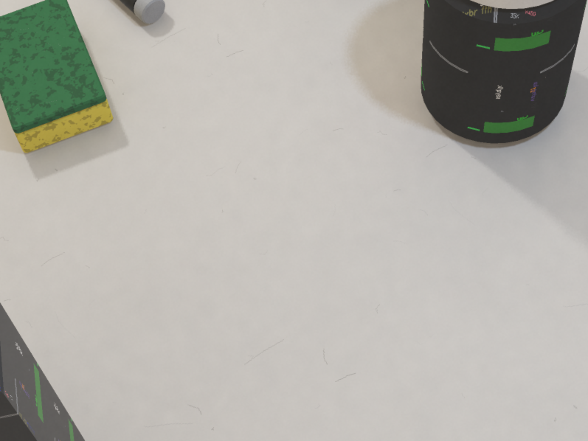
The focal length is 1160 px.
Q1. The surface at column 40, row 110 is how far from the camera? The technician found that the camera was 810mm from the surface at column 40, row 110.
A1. 810mm

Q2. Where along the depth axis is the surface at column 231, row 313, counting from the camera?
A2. 755mm

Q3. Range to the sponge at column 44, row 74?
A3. 827mm

